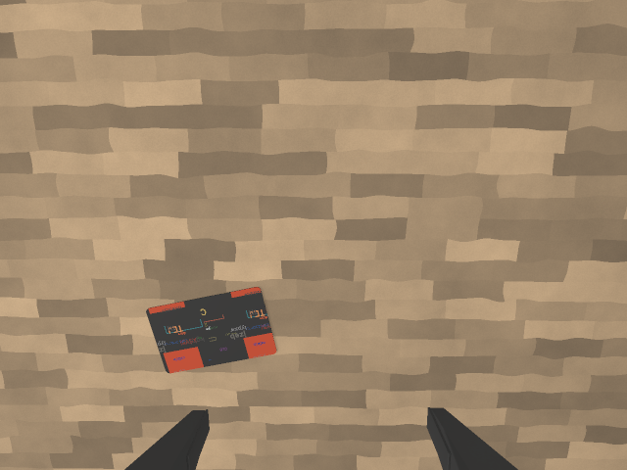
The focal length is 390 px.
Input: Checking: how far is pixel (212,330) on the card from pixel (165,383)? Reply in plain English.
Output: Roughly 59 mm in a straight line.
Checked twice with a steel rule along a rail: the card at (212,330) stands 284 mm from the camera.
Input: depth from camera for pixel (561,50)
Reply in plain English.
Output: Depth: 238 mm.
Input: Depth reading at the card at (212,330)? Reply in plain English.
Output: 284 mm.
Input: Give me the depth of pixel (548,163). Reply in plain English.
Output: Depth: 253 mm.
